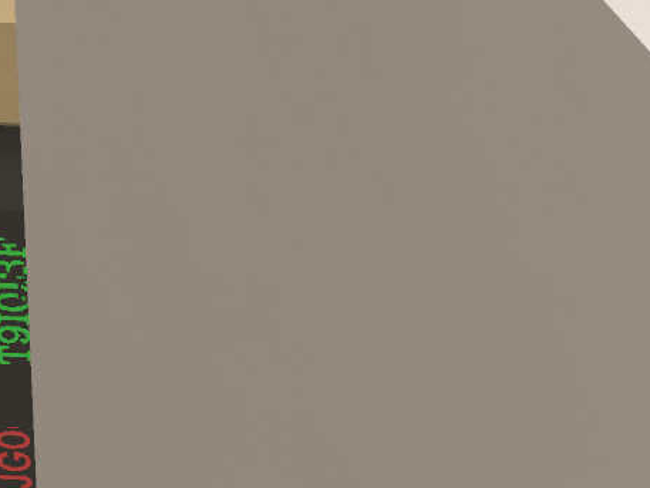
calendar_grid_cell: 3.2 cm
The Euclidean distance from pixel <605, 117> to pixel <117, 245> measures 8.7 cm.
